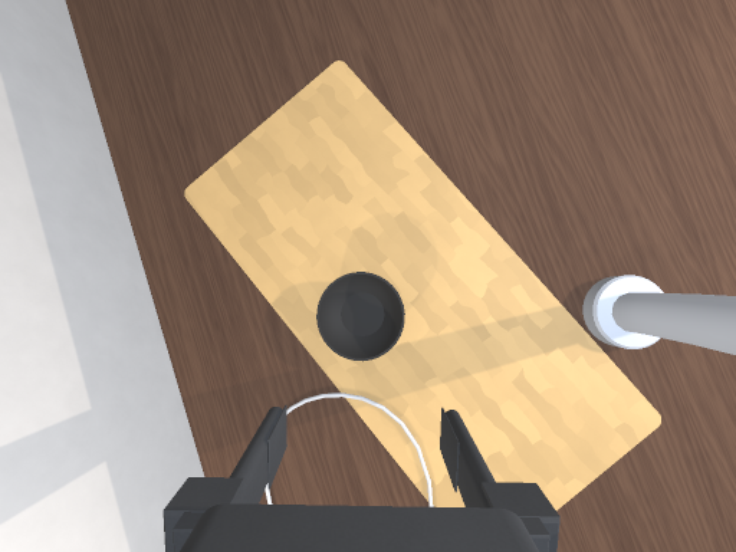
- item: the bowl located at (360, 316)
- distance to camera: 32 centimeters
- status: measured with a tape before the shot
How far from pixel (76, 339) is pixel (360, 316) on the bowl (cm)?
~41.9 centimeters
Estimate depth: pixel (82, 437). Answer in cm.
~39.8 centimeters
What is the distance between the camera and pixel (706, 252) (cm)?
~30.8 centimeters
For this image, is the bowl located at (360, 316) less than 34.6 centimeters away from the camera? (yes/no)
yes
